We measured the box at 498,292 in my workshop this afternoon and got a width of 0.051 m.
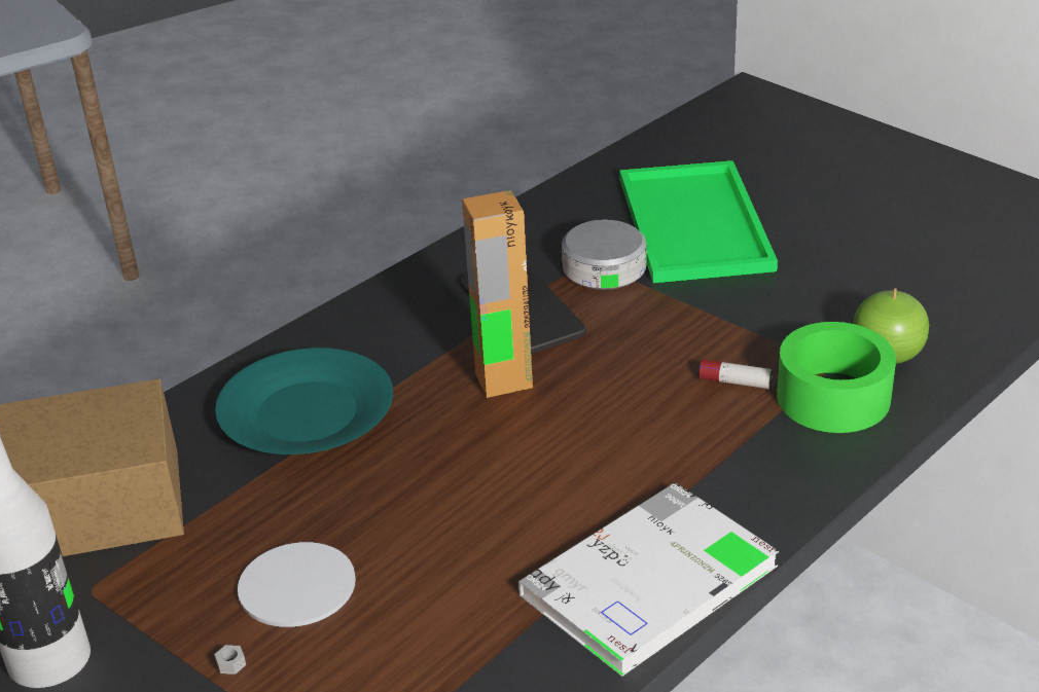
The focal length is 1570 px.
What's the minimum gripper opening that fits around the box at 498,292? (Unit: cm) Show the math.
Real span = 5.1 cm (your figure)
There's nothing to calculate: the width is 5.1 cm.
